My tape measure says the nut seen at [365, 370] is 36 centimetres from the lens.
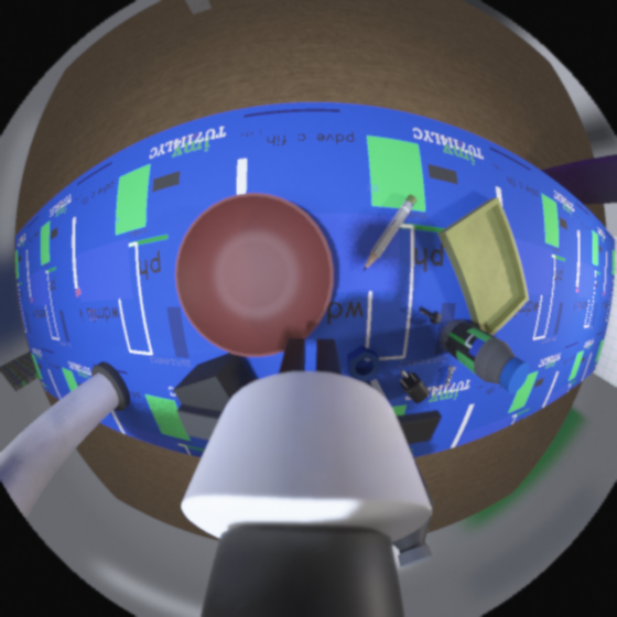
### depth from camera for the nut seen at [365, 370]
36 centimetres.

